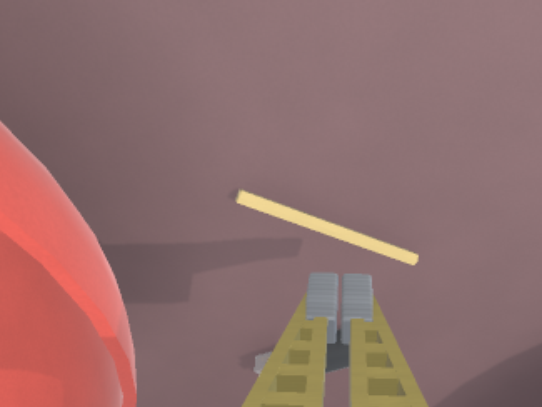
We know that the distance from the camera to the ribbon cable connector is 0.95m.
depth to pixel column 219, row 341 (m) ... 0.199
